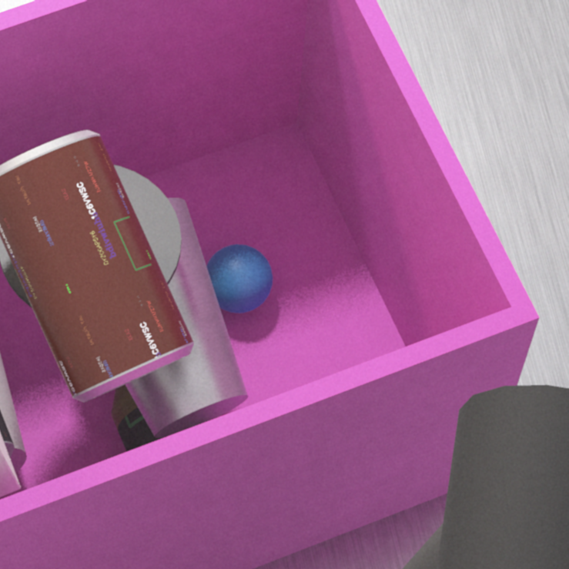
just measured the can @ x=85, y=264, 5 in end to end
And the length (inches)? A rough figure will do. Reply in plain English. The true length of the can @ x=85, y=264, not its pixel size, is 5 in.
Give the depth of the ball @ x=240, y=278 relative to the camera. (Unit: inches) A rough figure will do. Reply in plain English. The distance from the camera to the ball @ x=240, y=278 is 57 in.
